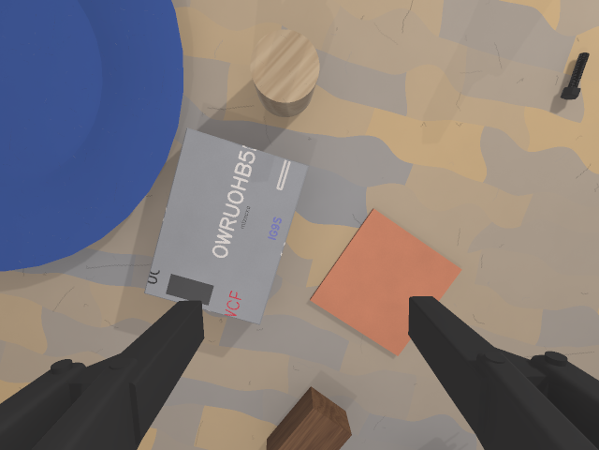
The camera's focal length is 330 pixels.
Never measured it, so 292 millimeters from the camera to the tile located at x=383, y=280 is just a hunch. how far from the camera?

around 245 millimeters

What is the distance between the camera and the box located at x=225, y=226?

around 212 millimeters

